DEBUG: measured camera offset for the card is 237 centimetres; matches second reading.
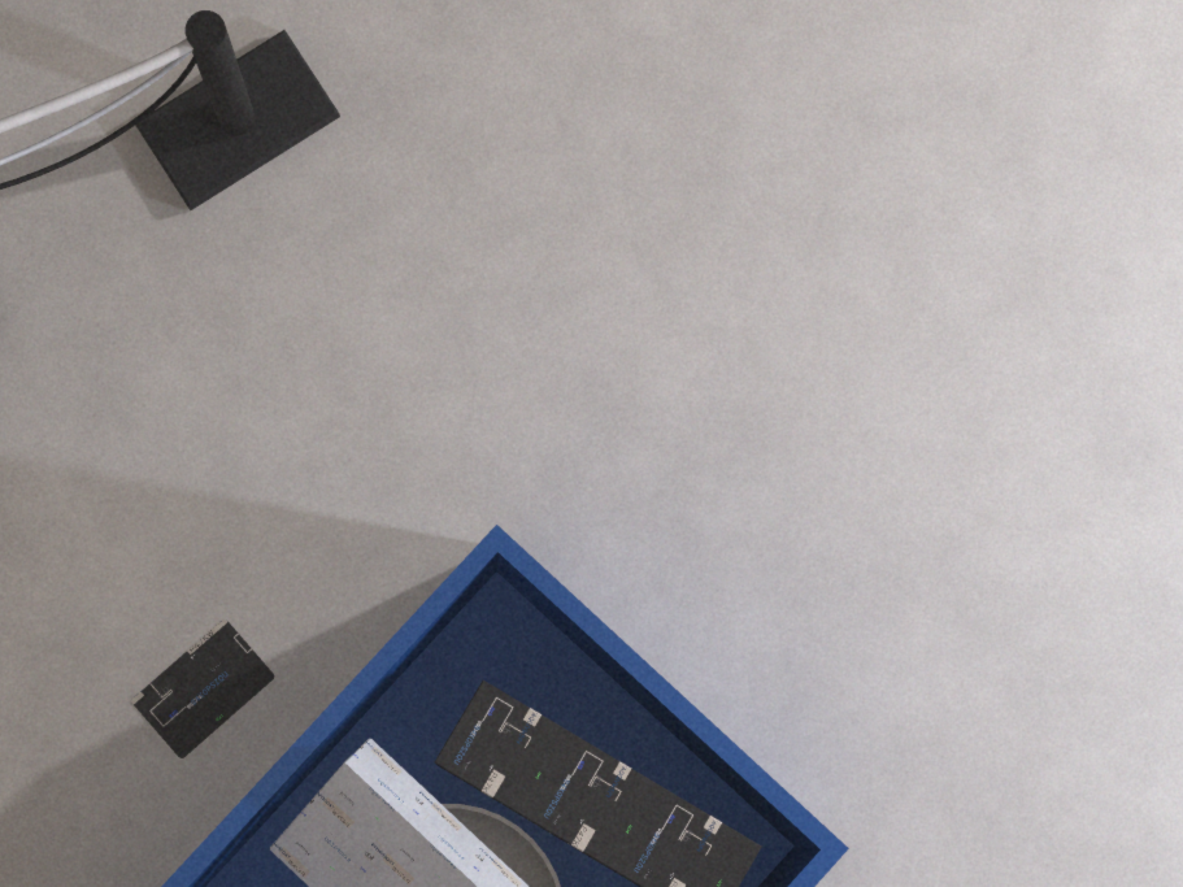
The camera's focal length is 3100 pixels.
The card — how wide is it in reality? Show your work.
Depth = 237.0 cm (your figure)
Edge pixels: (178, 660), (228, 718)
Size in pixels = √((228 - 178)² + (718 - 660)²) = 77 px
Actual size = depth · size in pixels / focal length = 237.0 · 77 / 3100 = 5.9 cm
